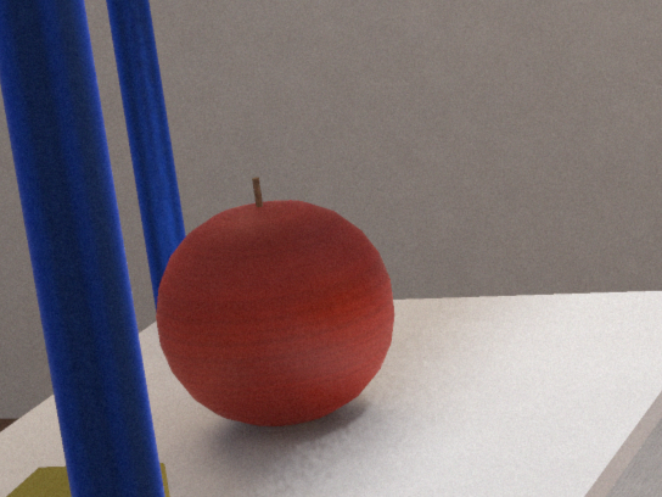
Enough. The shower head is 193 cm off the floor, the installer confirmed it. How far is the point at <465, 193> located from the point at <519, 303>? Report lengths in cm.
312.1
